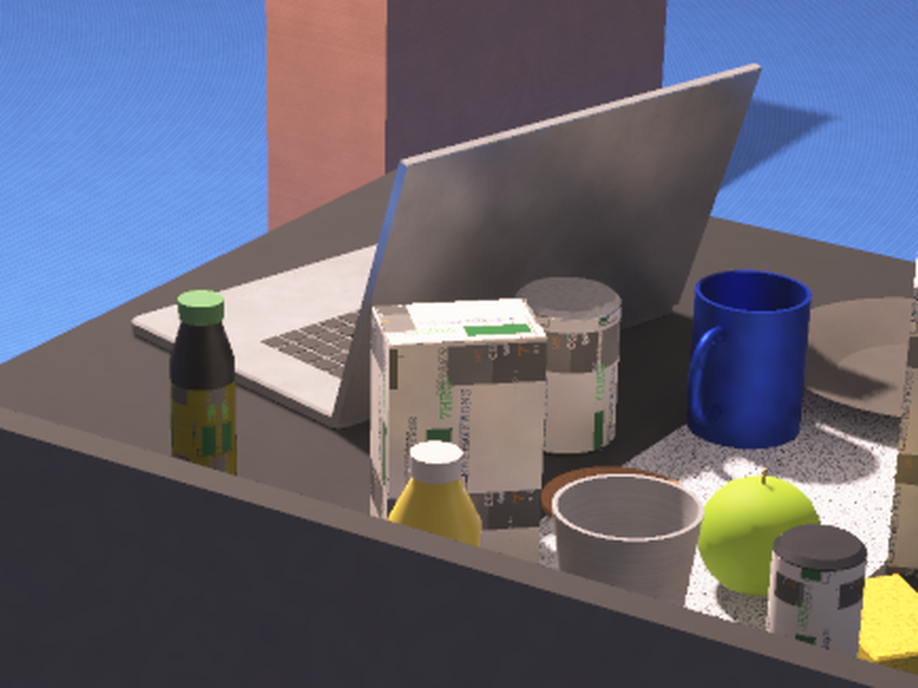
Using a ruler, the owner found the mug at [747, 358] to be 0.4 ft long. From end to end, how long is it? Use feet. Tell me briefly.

0.4 ft end to end.

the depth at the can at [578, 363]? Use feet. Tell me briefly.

Depth: 5.7 ft.

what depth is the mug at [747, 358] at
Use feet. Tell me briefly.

That's 5.8 ft.

